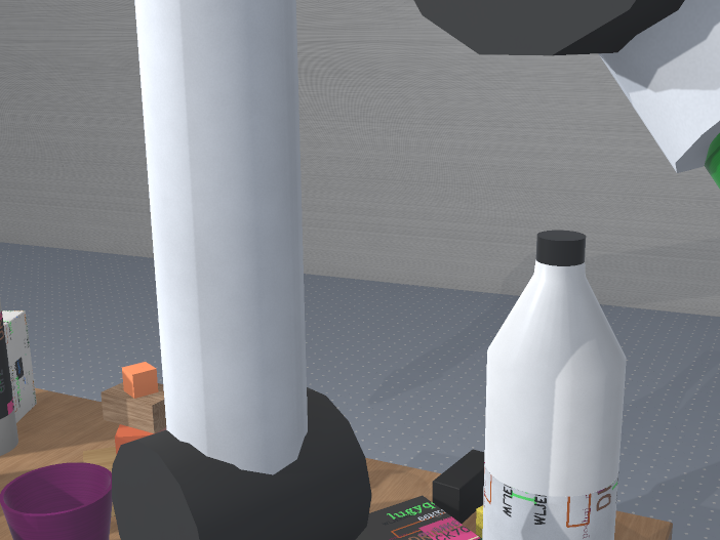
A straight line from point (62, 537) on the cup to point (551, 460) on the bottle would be 39.2 cm long.
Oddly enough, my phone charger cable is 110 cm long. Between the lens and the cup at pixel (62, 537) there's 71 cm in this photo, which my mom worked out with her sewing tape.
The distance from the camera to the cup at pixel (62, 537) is 71 cm.
